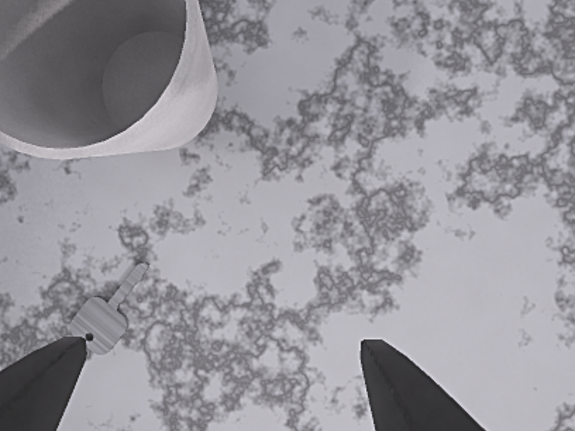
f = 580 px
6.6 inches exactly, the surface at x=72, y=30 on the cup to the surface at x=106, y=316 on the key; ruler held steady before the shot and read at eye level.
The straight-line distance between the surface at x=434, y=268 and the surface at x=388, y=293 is 1.2 inches.
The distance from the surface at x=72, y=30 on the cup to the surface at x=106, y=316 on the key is 6.6 inches.
